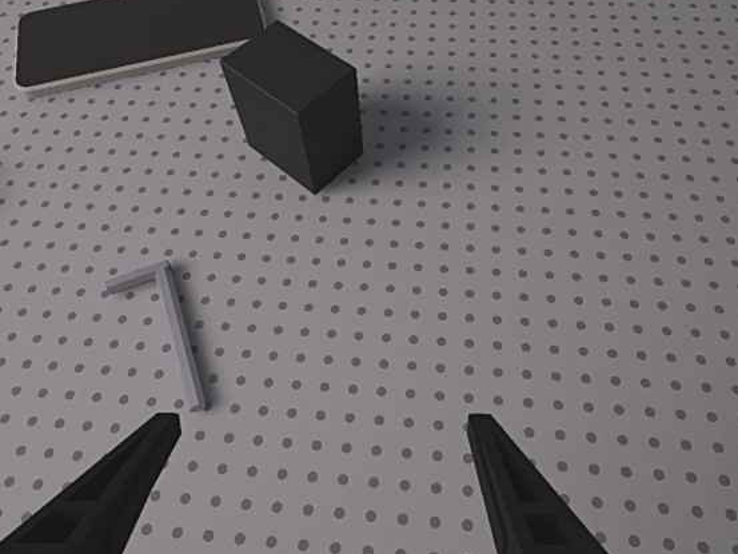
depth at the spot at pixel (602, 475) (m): 0.218
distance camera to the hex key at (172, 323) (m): 0.252
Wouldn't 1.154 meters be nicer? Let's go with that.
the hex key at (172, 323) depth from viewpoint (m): 0.252
